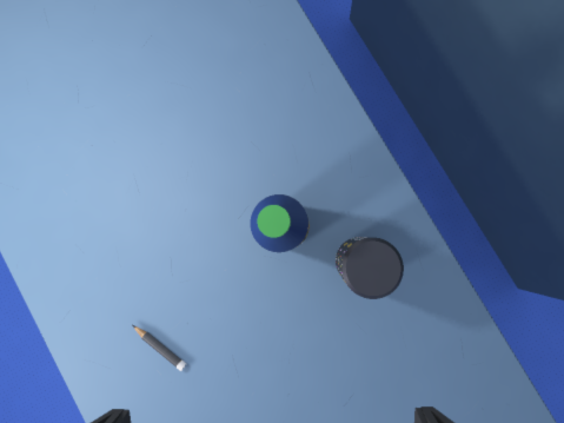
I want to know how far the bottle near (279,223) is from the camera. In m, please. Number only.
0.337
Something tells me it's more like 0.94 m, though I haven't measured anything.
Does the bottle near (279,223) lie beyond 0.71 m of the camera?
Nope.
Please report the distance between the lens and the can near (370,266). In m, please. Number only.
0.385
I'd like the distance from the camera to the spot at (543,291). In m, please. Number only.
1.01
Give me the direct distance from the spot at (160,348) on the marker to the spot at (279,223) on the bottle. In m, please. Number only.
0.298
